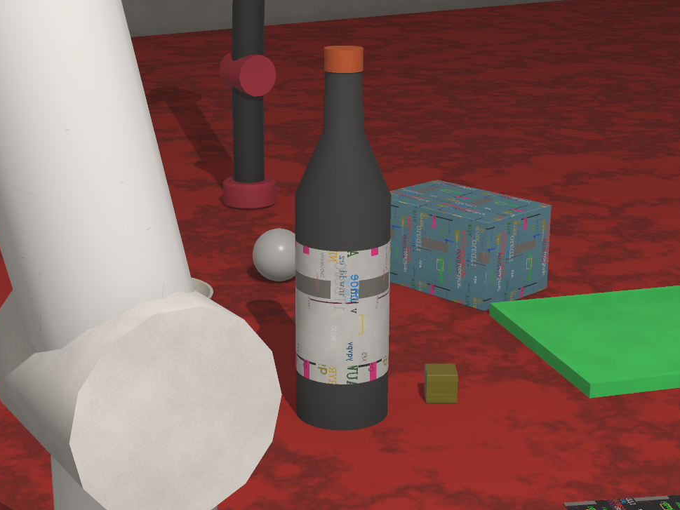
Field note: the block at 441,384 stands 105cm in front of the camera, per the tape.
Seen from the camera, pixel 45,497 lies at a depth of 89cm.
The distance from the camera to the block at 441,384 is 105cm.
